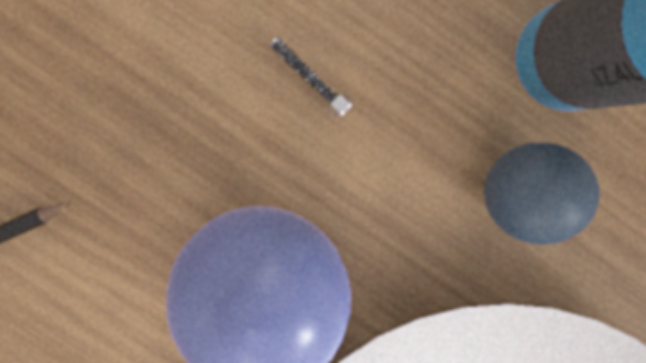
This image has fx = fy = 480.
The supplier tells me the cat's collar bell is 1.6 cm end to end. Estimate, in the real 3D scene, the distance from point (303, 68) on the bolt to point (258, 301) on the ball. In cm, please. I get 9.7 cm.
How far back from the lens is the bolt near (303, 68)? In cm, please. Looks like 19.4 cm.
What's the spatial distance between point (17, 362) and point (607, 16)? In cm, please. I'd say 26.3 cm.
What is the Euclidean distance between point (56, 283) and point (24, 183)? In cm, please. Around 4.6 cm.
